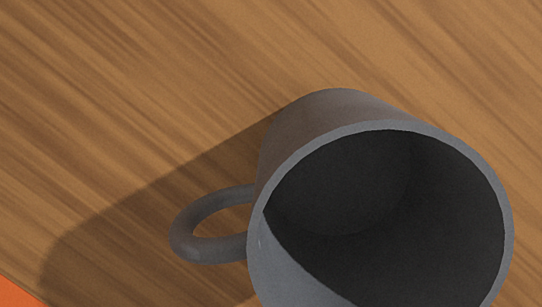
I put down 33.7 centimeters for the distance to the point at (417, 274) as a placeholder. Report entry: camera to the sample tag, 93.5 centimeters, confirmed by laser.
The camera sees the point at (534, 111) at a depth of 22.4 centimeters.
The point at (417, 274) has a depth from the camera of 17.7 centimeters.
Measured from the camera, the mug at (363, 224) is 23.6 centimeters away.
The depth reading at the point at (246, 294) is 25.2 centimeters.
